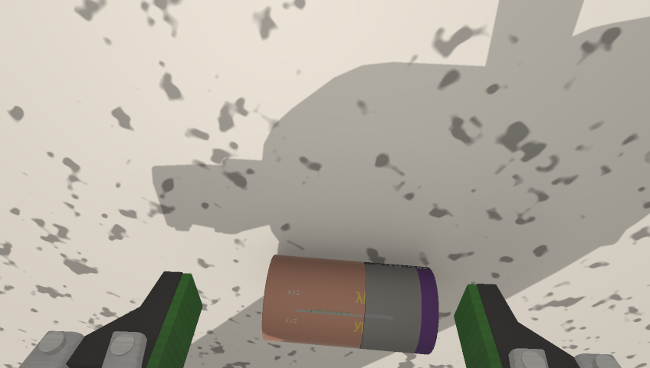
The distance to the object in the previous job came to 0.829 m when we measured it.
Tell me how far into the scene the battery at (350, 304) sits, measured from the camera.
0.107 m

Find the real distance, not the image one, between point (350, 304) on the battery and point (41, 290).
0.128 m

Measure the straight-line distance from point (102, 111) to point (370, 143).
0.069 m

